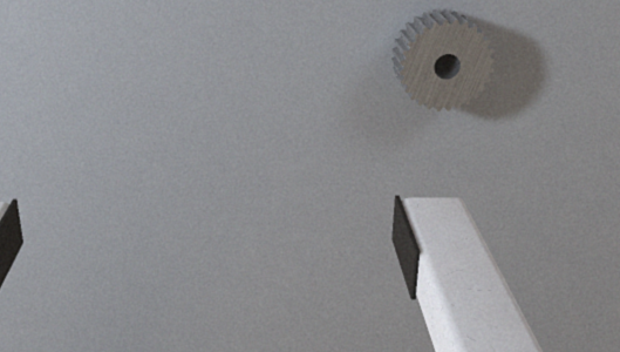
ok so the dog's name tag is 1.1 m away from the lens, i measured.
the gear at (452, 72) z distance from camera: 0.384 m.
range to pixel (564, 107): 0.415 m.
